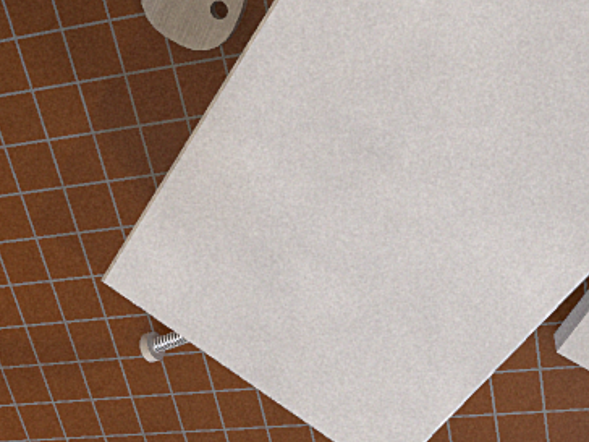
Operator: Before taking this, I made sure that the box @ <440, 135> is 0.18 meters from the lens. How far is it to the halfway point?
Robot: 0.09 meters
